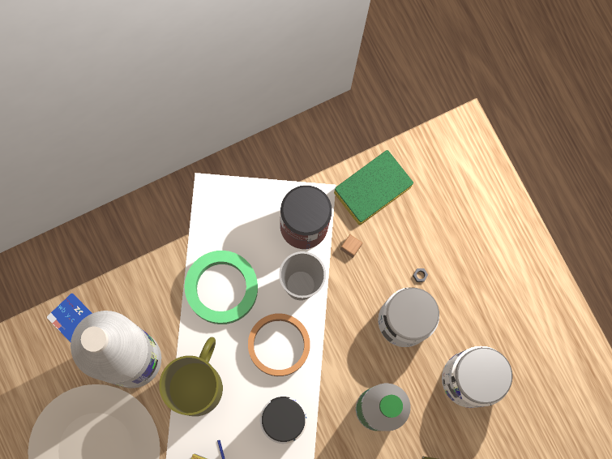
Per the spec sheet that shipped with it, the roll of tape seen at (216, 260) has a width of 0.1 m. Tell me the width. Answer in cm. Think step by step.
Real size = 10.0 cm (as stated)
There's nothing to calculate: the width is 10.0 cm.
